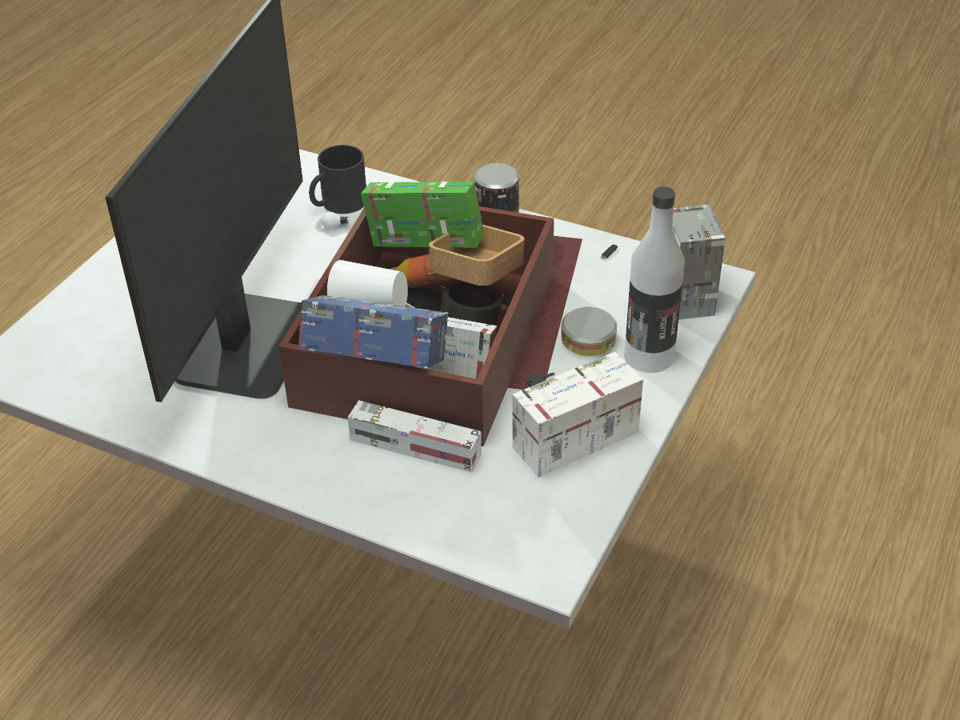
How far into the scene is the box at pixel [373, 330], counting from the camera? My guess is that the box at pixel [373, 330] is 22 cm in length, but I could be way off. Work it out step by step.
Physical span ~ 20.5 cm
Opposite edges: (300, 320), (444, 341)
Span in the image = sqrt((444 - 300)**2 + (341 - 320)**2) = 146 px
Focal length ~ 1330 px
Distance = focal length * physical span / span in the image = 1330 * 20.5 / 146 = 186.7 cm
